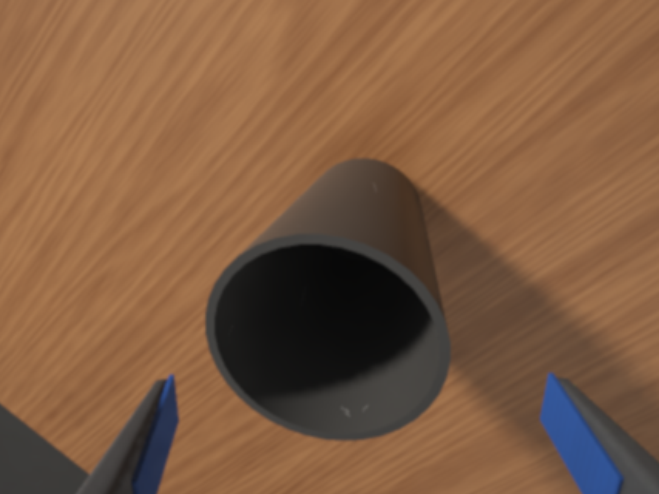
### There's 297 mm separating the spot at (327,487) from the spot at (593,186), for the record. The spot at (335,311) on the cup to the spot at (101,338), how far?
214 mm

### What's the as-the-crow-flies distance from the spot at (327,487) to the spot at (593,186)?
297 mm

